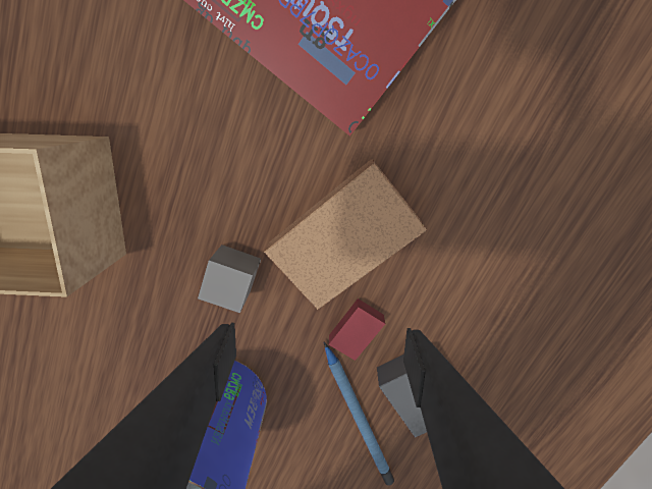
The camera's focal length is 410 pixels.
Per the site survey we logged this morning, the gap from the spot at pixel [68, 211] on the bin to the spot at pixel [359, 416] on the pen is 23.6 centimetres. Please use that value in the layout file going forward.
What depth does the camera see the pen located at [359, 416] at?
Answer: 30.8 centimetres.
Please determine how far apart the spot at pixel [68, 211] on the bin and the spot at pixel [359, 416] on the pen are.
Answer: I get 23.6 centimetres.
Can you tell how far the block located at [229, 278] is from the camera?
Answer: It's 25.3 centimetres away.
